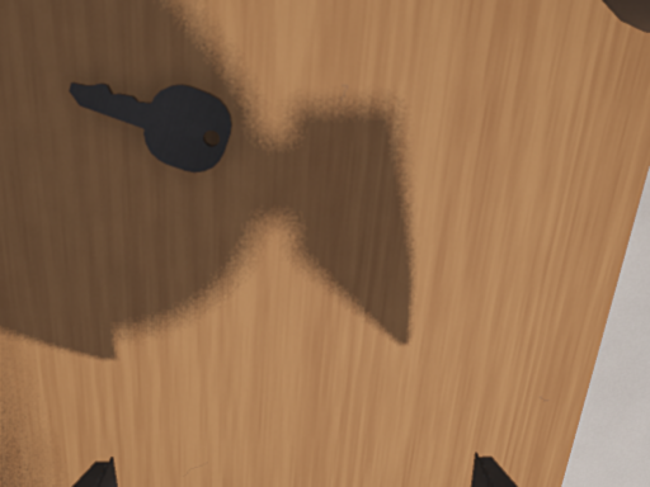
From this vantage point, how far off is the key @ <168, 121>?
13.3 cm
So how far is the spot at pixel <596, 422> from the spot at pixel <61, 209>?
17.2 cm
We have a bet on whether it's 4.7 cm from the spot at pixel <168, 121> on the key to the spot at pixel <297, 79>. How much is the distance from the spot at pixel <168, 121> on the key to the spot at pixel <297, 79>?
3.3 cm
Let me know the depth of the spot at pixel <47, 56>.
12.9 cm
